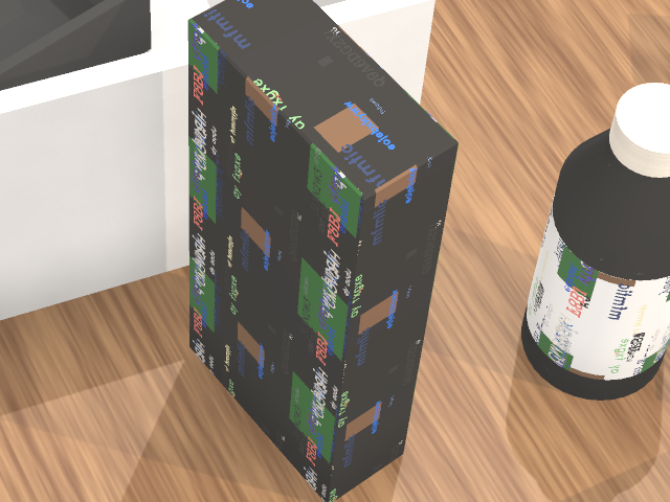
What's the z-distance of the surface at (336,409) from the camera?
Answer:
Approx. 25.4 in
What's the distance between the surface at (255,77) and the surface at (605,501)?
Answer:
Approx. 9.1 in
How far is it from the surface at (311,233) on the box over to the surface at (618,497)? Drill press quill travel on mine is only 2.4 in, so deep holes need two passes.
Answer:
Approx. 7.4 in
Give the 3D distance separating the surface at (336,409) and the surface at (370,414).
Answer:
Approx. 0.9 in
